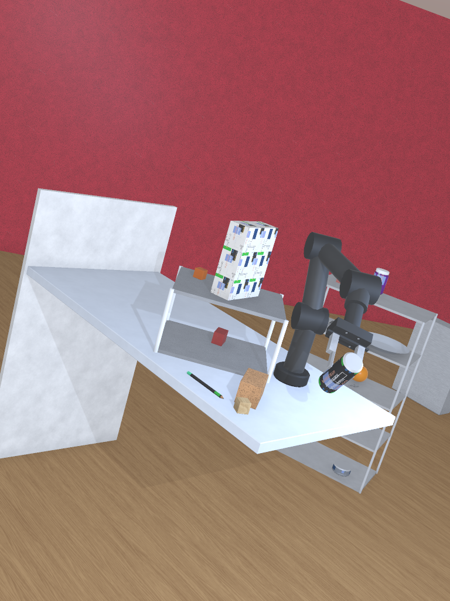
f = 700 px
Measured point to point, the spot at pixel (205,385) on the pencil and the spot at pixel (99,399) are 1.1 m apart.
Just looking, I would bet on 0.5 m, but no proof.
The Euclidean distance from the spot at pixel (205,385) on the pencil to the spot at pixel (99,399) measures 1.1 m.
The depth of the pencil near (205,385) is 1.8 m.
